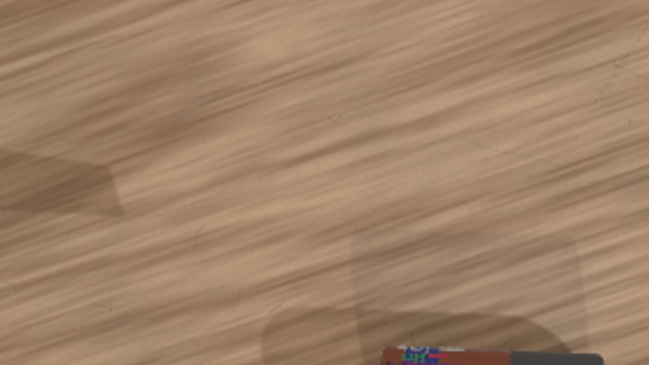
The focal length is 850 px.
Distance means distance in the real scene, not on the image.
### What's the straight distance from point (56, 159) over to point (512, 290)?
about 14.4cm

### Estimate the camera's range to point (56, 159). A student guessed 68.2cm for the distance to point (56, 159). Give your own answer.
about 27.3cm

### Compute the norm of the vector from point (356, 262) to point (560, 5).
about 9.8cm

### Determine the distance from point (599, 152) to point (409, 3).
about 7.2cm

